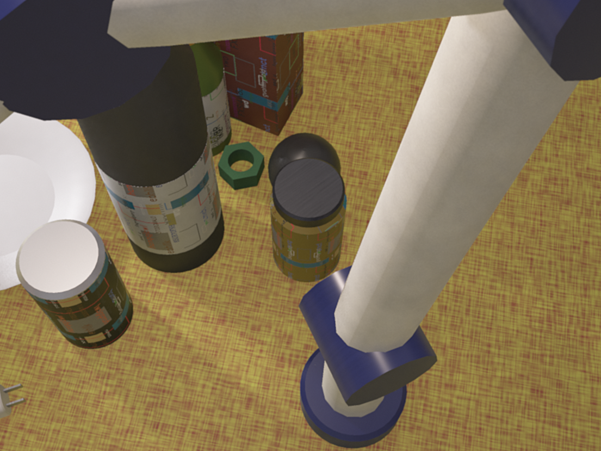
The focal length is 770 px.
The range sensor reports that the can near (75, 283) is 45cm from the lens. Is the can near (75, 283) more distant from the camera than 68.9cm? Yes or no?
No.
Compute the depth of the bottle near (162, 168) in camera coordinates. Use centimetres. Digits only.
43.6
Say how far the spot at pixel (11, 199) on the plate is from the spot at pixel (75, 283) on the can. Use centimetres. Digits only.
16.8
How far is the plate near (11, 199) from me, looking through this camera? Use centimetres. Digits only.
58.3
